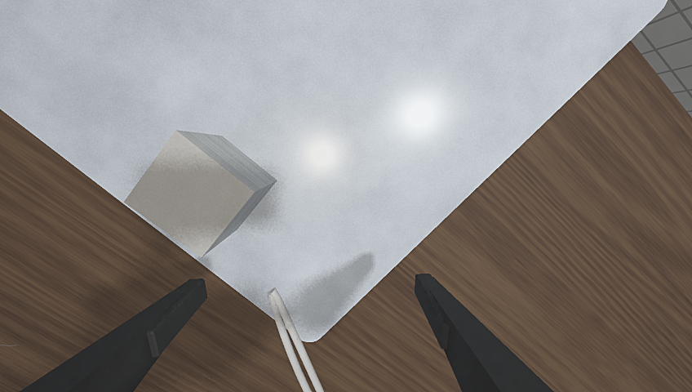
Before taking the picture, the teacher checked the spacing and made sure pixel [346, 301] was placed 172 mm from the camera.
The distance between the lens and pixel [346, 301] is 172 mm.
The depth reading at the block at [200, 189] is 111 mm.
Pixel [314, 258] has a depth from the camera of 165 mm.
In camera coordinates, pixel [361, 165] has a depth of 154 mm.
